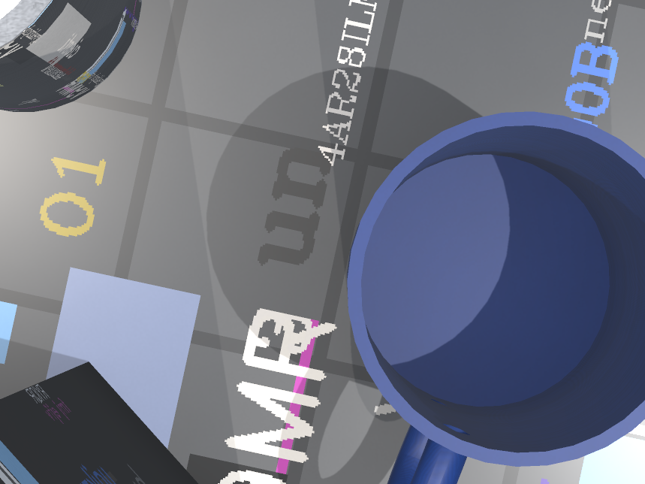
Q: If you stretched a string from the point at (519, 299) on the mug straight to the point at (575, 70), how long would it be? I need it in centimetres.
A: 6.7 cm.
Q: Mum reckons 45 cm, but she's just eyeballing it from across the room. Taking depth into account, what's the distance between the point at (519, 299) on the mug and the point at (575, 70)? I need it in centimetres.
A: 6.7 cm.
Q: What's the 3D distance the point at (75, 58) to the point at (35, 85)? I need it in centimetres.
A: 1.2 cm.
